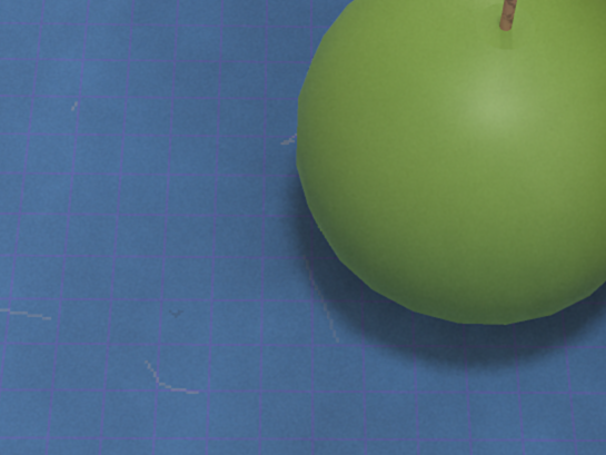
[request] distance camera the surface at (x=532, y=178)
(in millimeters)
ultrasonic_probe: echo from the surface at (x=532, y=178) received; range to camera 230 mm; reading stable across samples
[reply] 230 mm
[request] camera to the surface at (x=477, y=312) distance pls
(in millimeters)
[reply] approximately 247 mm
